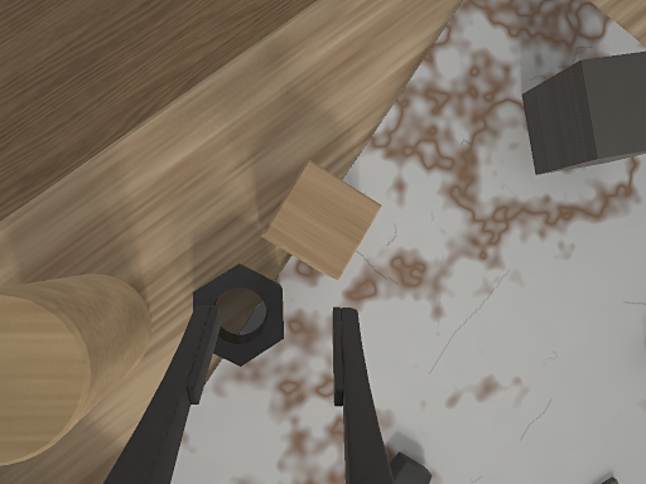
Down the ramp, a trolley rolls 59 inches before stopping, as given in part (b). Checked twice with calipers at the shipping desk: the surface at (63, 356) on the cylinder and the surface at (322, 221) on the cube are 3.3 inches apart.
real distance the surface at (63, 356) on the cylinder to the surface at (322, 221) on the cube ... 3.3 inches
